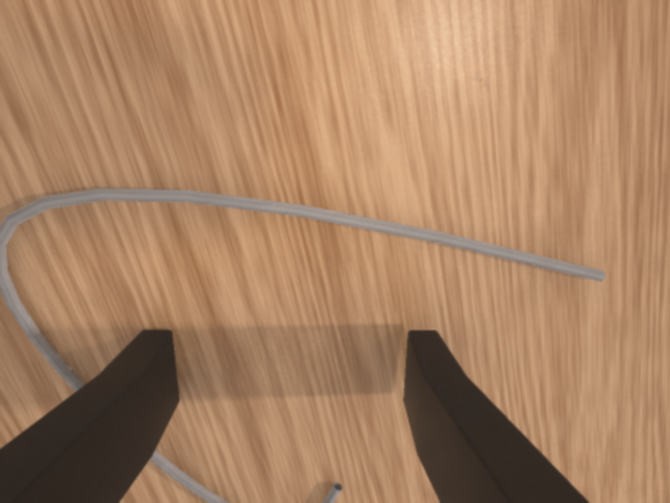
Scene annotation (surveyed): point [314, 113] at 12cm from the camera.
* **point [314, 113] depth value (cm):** 12
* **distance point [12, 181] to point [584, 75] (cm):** 15.3
